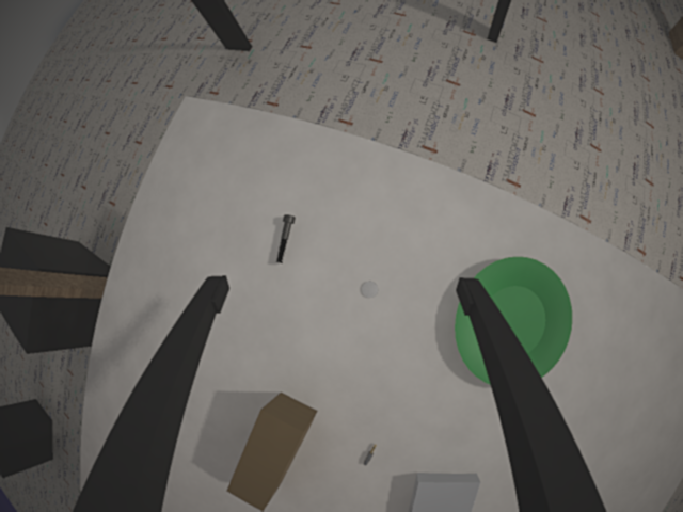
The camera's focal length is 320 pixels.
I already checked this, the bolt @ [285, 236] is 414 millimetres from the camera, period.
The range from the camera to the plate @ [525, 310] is 363 millimetres.
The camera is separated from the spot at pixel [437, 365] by 378 millimetres.
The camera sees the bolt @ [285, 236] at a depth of 414 millimetres.
